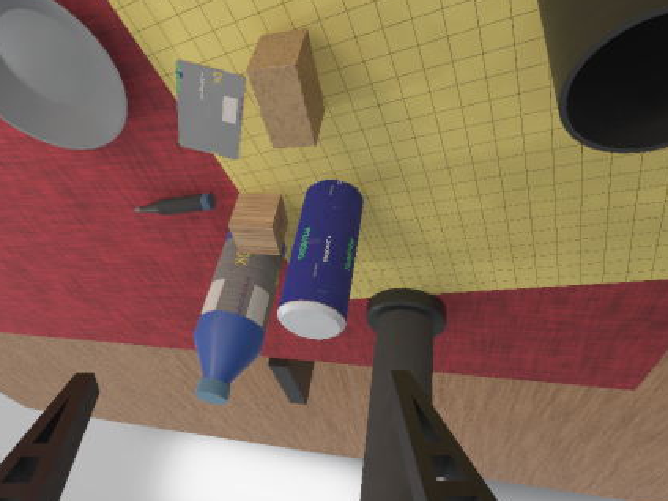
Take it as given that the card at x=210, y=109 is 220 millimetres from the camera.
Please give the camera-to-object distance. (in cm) 22 cm
